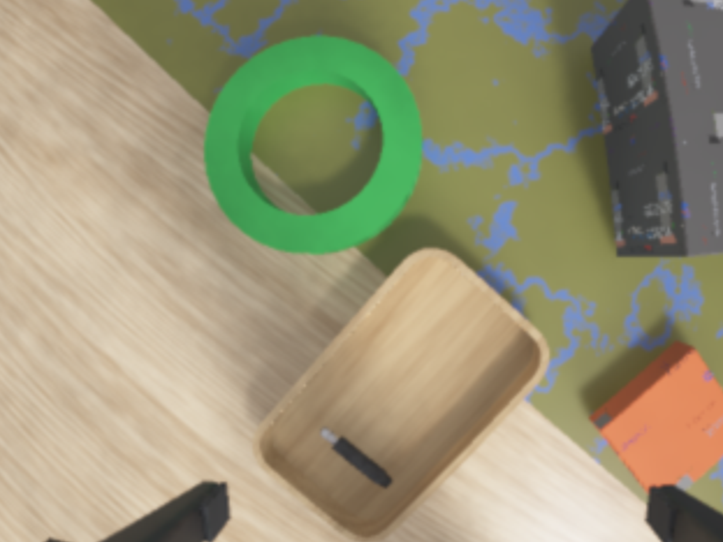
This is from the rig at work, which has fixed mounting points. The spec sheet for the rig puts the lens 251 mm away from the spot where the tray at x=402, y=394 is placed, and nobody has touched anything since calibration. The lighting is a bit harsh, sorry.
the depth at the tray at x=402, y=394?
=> The depth is 251 mm.
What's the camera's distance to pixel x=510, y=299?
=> That's 247 mm.
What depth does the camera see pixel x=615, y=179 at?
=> 231 mm from the camera.
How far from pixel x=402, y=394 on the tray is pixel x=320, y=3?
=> I get 195 mm.
